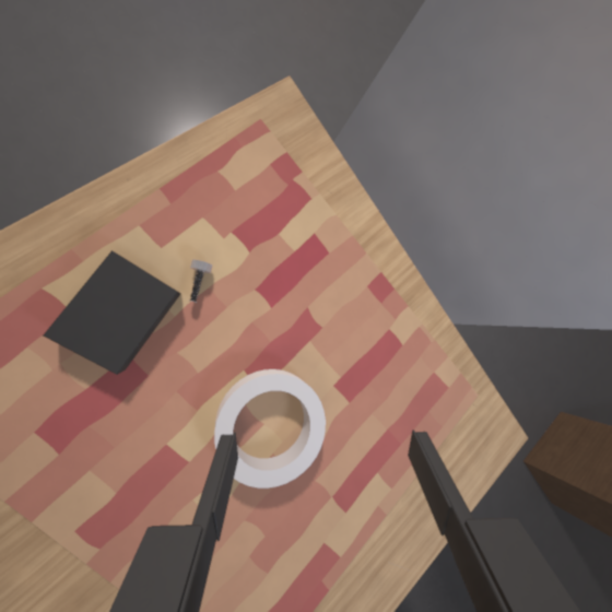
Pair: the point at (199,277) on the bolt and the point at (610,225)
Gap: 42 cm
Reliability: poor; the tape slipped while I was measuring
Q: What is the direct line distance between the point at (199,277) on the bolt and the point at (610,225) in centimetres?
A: 54.2cm
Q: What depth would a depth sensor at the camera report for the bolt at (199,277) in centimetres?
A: 27.1cm
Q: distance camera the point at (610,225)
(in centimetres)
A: 39.2cm
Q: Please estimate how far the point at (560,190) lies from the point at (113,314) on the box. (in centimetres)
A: 58.4cm
